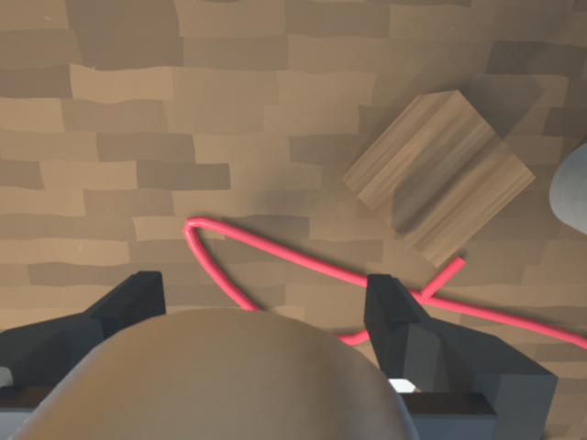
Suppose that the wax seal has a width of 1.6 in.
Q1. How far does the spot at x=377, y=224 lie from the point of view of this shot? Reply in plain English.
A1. Roughly 6.5 in from the viewpoint.

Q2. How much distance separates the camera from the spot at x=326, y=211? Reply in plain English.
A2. Depth: 6.4 in.

